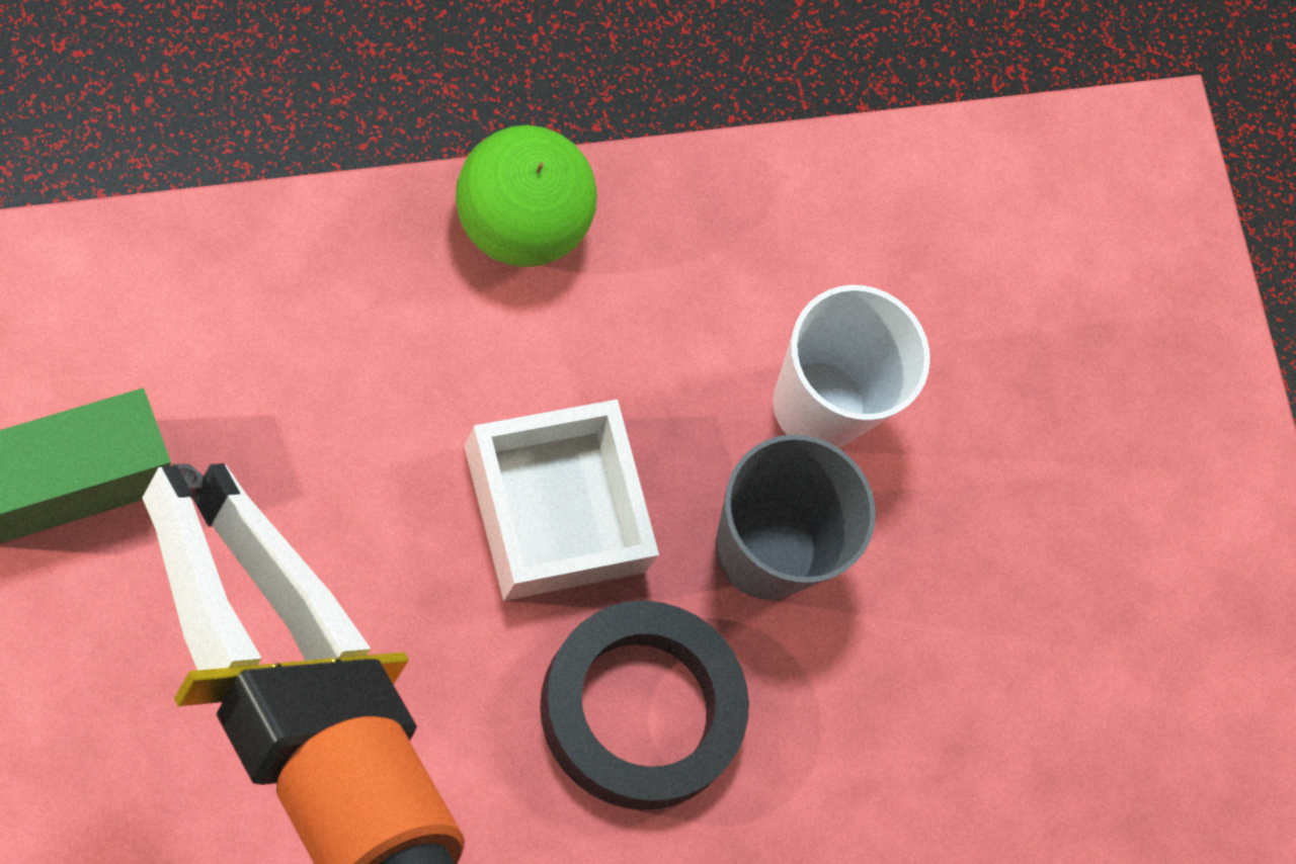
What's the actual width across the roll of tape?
around 0.11 meters

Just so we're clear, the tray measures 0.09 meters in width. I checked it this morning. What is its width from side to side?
0.09 meters

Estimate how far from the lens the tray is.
around 2.05 meters

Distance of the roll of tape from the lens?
around 2.01 meters

